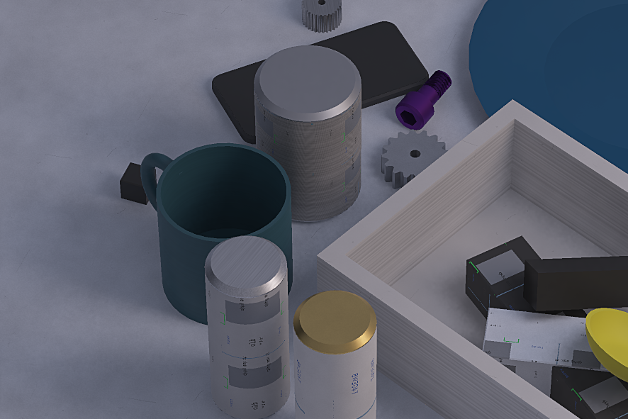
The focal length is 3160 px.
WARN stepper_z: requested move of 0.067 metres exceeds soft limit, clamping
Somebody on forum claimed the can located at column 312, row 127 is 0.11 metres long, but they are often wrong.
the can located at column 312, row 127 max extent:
0.13 metres
